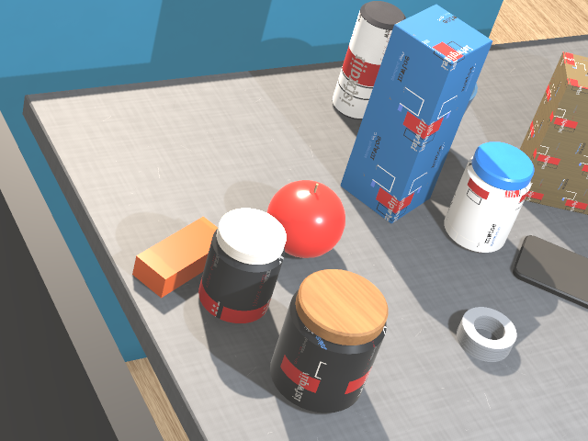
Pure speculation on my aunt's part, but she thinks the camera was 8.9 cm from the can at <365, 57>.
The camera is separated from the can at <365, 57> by 146.3 cm.
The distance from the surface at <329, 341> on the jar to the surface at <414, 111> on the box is 30.3 cm.
